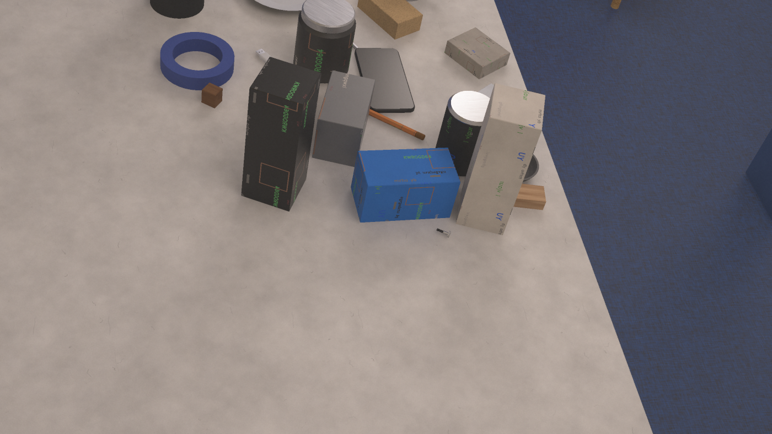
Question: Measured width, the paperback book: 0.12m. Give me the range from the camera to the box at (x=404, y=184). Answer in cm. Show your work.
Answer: Actual size ≈ 9.8 cm
Opposite edges: (404, 149), (406, 220)
Size in pixels = sqrt((406 - 404)^2 + (220 - 149)^2) = 71 px
Focal length ≈ 990 px
Depth = focal length * actual size / size in pixels = 990 * 9.8 / 71 = 136.6 cm
